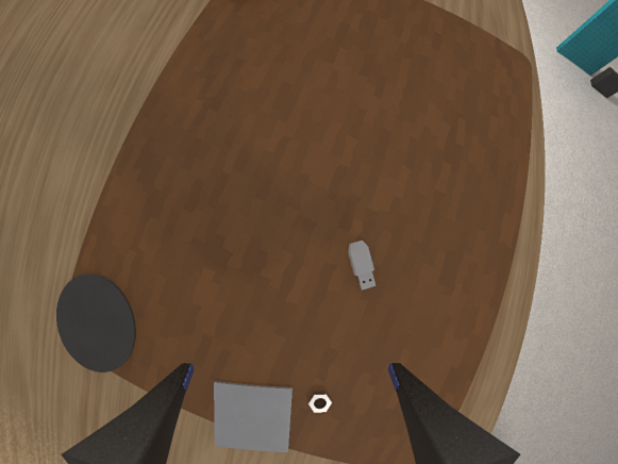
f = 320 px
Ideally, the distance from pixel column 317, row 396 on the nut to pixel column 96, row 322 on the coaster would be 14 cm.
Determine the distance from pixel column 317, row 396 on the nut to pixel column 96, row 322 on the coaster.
19.8 cm
